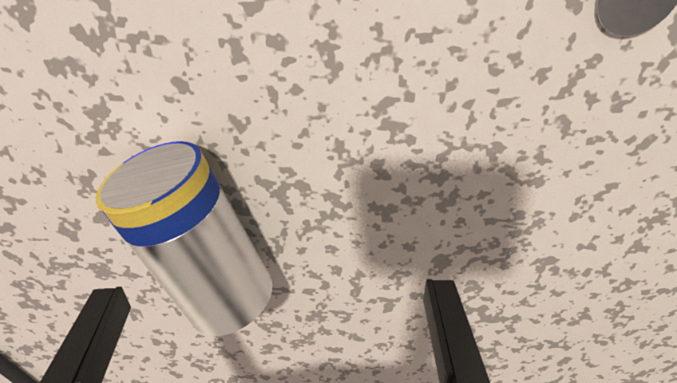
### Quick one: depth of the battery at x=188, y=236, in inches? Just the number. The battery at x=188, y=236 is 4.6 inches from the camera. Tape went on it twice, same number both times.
4.6

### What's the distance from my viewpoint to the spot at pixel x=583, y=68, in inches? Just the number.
4.5

